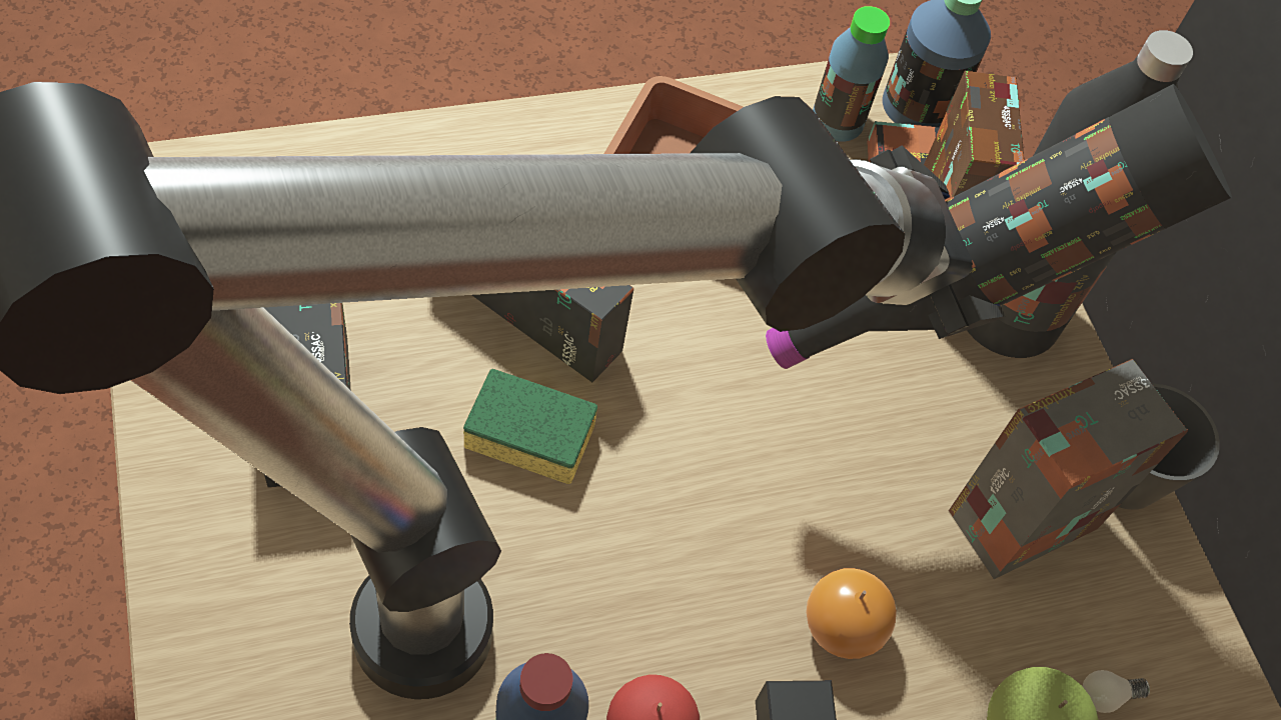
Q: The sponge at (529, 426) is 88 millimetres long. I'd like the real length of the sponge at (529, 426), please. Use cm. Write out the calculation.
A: Actual size ~ 8.8 cm (as stated)
There's nothing to calculate: the length is 8.8 cm.
